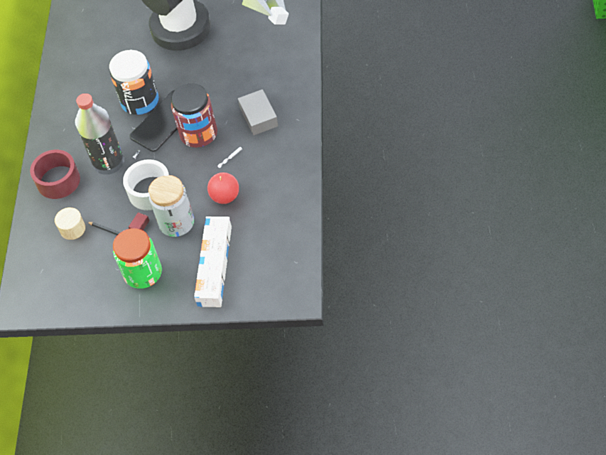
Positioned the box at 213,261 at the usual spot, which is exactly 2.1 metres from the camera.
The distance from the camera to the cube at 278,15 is 2.16 metres.
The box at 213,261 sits 2.1 metres from the camera.
